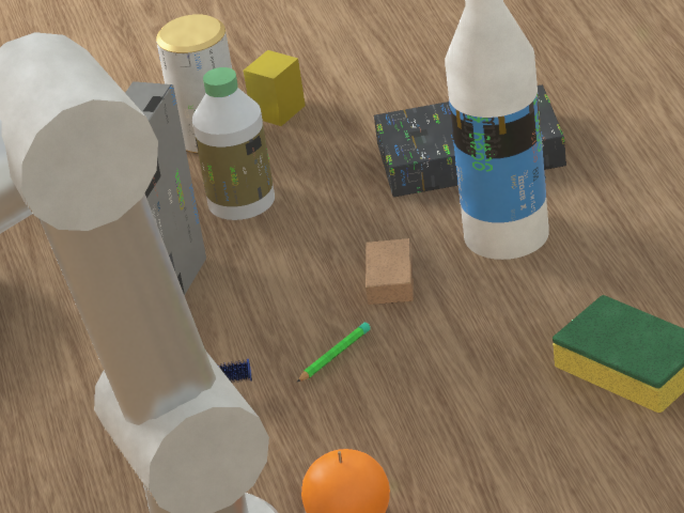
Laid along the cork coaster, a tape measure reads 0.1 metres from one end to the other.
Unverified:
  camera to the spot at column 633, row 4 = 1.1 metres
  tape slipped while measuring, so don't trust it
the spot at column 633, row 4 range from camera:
2.4 metres
